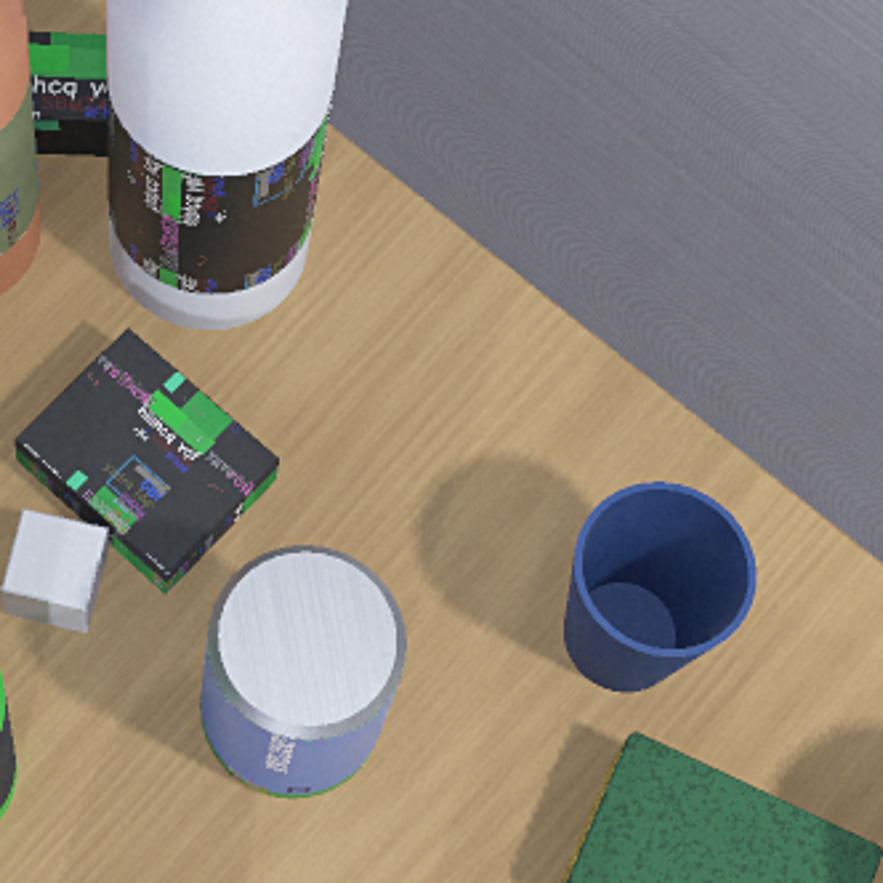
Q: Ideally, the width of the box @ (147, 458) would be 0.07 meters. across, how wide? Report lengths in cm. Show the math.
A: Distance ≈ 107.5 cm
Edges: (67, 386), (226, 531)
Span in pixels = √((226 - 67)² + (531 - 386)²) = 215 px
Focal length ≈ 2600 px
Real span = distance · span in pixels / focal length = 107.5 · 215 / 2600 = 8.9 cm
